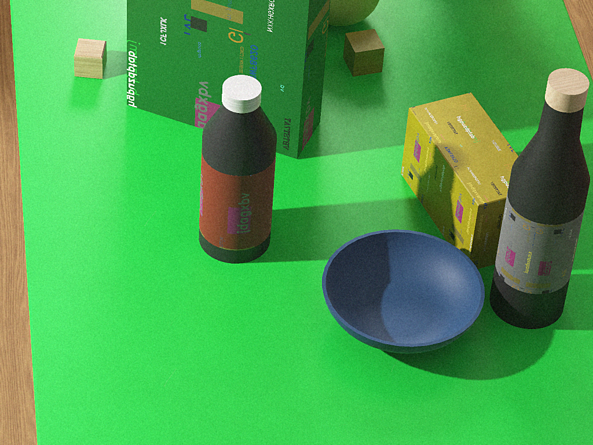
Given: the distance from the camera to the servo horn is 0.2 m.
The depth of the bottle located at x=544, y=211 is 1.57 m.
